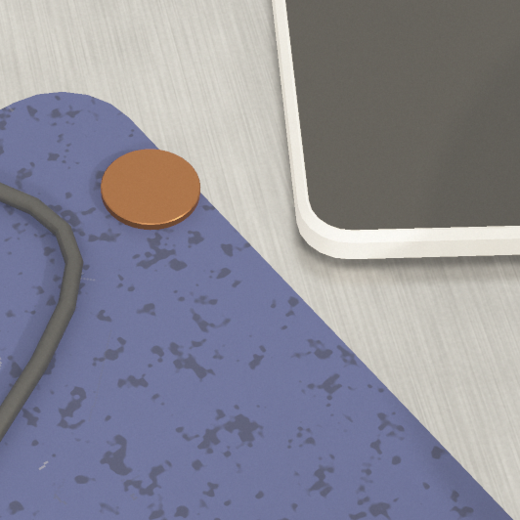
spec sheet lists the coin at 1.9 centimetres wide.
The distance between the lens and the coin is 44.9 centimetres.
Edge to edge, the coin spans 1.9 centimetres.
